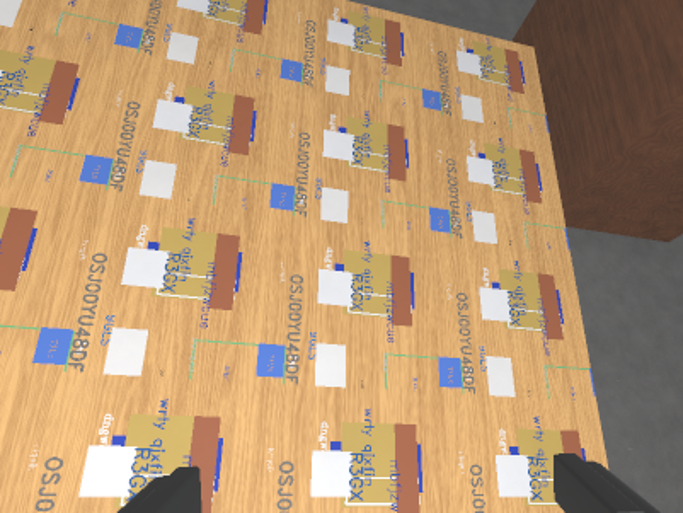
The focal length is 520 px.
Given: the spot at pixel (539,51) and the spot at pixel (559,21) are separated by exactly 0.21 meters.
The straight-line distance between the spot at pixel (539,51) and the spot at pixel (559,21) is 0.21 meters.
